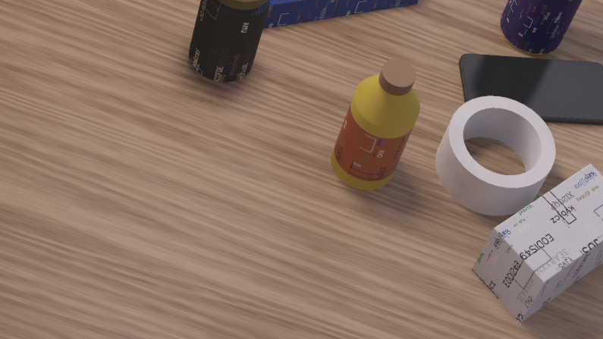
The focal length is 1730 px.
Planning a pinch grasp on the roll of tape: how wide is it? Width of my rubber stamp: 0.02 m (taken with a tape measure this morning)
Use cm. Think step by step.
Distance from the camera ~ 159.1 cm
Endpoints: (446, 131), (544, 180)
Size in the image = sqrt((544 - 446)**2 + (180 - 131)**2) = 110 px
True size = distance from the camera * size in the image / focal length = 159.1 * 110 / 1730 = 10.1 cm
